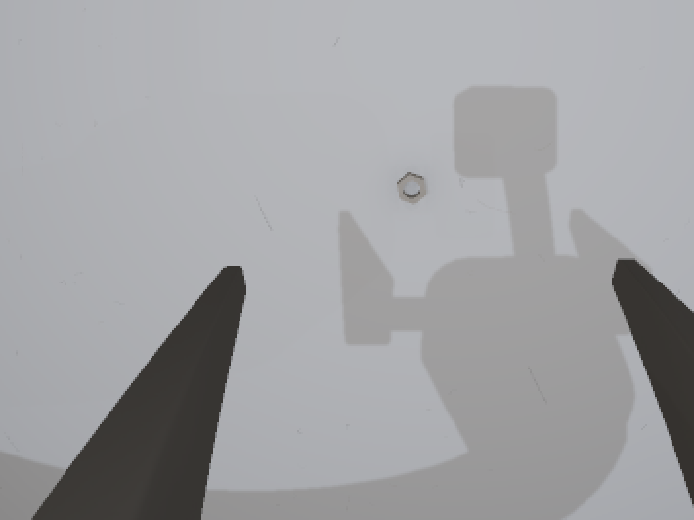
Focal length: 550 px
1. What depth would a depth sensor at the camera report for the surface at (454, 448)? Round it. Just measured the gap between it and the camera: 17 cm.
17 cm
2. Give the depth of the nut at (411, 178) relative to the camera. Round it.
14 cm
